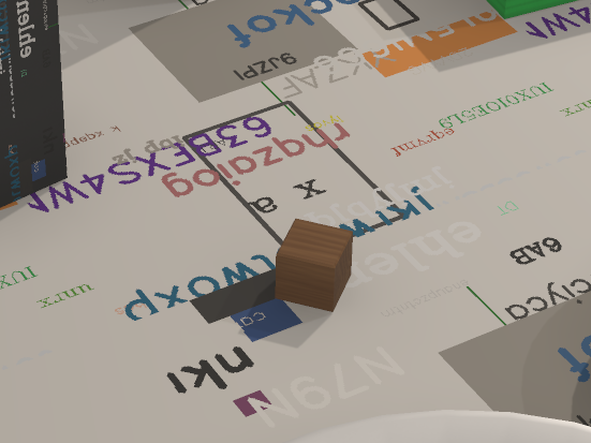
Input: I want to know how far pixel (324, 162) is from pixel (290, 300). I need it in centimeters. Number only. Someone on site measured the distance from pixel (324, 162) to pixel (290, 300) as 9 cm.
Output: 9
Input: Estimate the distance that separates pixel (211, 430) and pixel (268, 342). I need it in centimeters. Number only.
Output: 5.1
